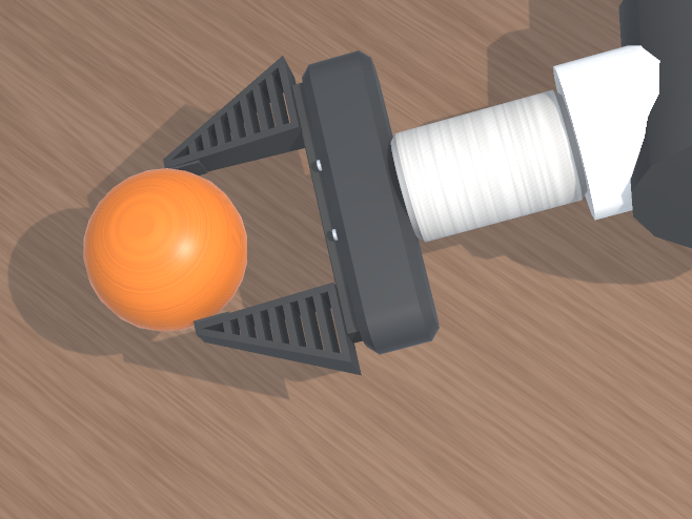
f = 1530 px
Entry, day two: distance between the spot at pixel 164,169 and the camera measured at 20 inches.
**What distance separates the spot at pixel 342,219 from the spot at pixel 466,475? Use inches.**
4.8 inches

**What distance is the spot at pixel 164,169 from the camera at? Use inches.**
20 inches

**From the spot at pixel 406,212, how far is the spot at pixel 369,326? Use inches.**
1.6 inches

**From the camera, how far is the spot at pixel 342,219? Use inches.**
19.5 inches

